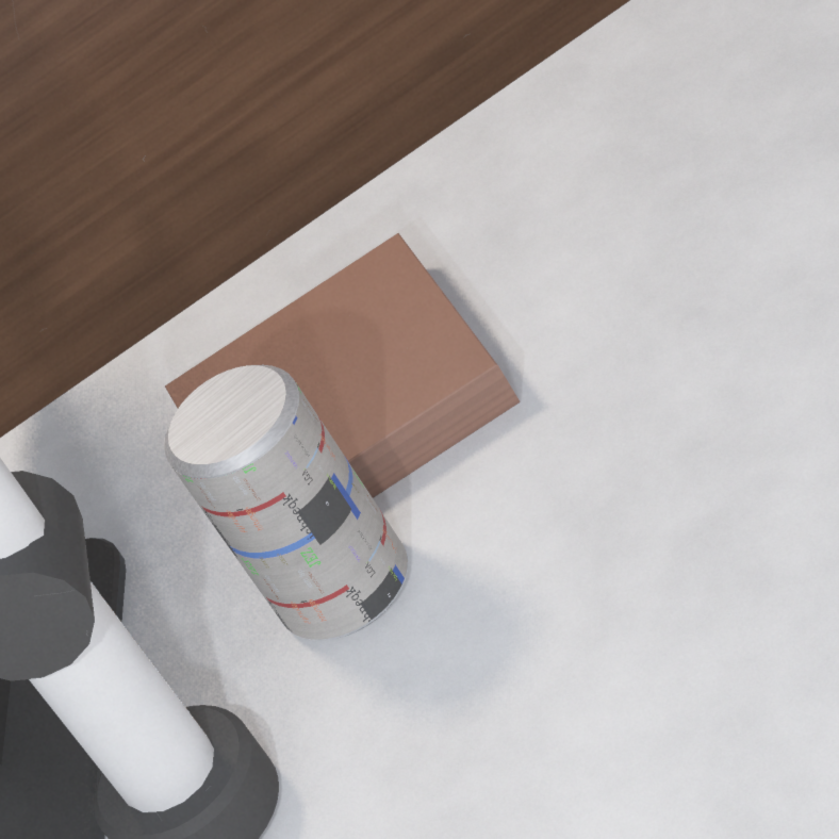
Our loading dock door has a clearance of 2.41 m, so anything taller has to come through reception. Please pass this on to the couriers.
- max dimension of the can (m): 0.13
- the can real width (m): 0.07
